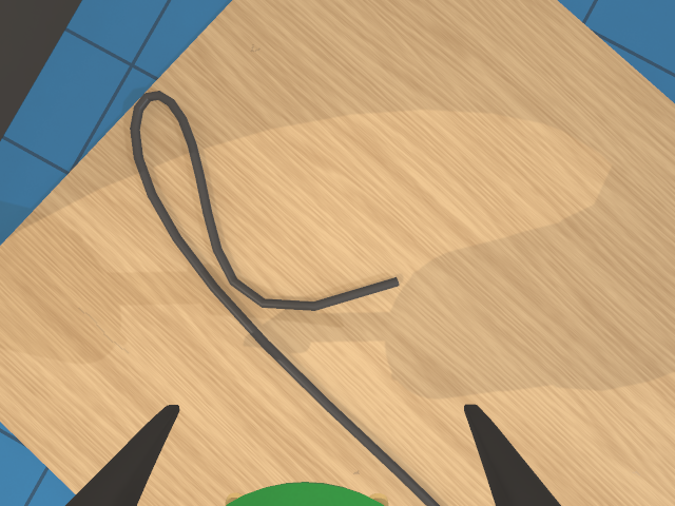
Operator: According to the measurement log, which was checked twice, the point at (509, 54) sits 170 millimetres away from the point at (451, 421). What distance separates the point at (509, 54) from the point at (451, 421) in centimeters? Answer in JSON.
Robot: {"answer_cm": 17}
